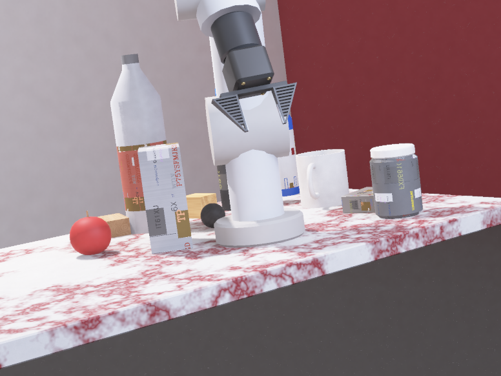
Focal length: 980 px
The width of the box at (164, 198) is 6 cm.
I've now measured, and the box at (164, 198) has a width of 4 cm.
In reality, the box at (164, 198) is 4 cm wide.
